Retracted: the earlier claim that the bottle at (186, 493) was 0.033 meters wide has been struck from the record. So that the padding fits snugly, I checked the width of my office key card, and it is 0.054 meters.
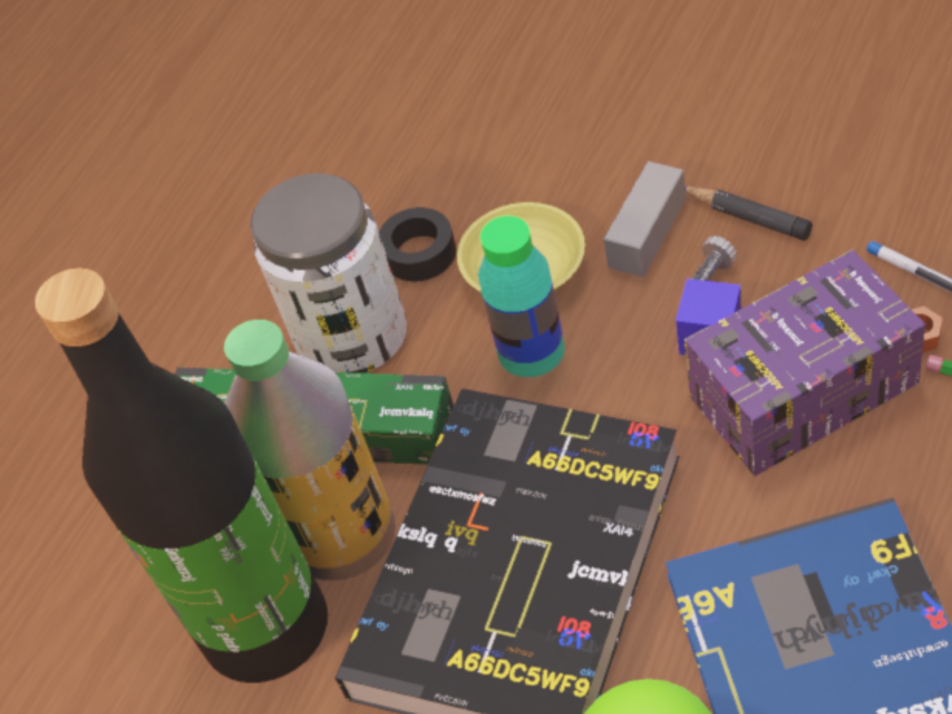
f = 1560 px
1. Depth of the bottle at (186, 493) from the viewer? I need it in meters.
Approximately 0.744 meters.
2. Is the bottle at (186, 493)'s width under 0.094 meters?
Yes.
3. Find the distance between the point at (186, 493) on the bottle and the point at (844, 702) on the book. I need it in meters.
Approximately 0.361 meters.
